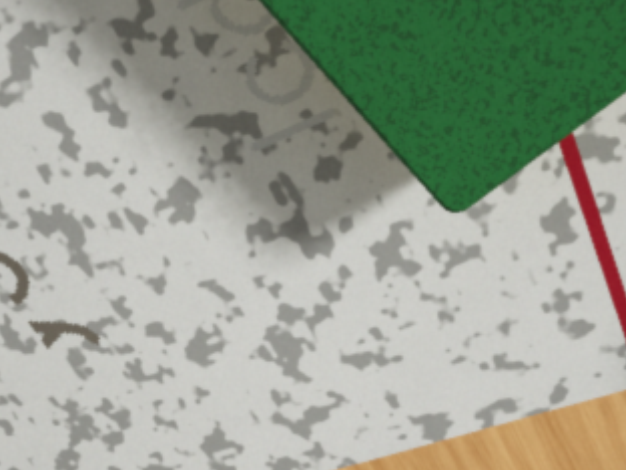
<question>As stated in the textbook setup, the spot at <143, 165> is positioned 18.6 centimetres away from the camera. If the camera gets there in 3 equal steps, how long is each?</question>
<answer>6.2 centimetres.</answer>
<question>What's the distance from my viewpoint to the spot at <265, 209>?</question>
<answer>Around 18.7 centimetres.</answer>
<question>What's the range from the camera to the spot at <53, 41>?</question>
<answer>Around 17.7 centimetres.</answer>
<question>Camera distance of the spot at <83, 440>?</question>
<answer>Around 22.3 centimetres.</answer>
